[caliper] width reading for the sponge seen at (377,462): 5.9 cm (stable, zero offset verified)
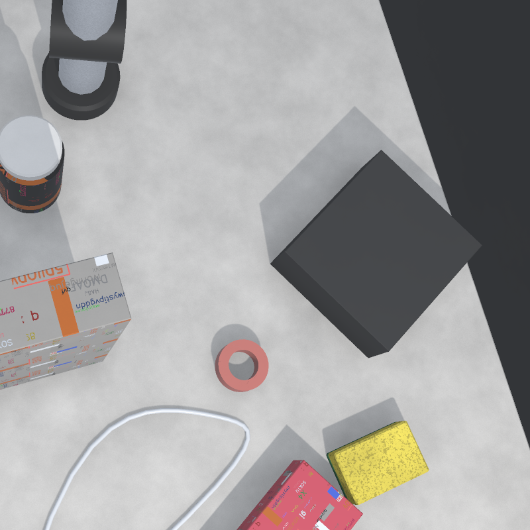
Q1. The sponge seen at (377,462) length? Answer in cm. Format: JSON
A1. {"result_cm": 9.1}

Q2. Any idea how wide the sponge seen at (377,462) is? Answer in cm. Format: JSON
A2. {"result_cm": 5.9}

